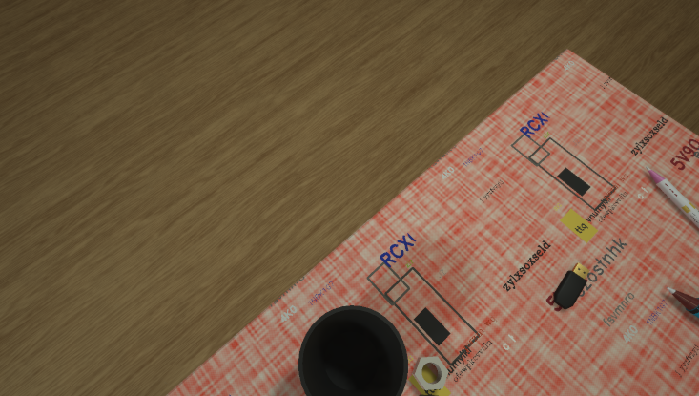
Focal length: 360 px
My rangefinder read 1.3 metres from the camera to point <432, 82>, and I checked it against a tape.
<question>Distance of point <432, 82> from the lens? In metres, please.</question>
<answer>1.3 metres.</answer>
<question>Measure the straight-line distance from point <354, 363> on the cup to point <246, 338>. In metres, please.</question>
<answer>0.098 metres.</answer>
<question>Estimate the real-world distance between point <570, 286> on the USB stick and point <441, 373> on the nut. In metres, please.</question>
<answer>0.146 metres.</answer>
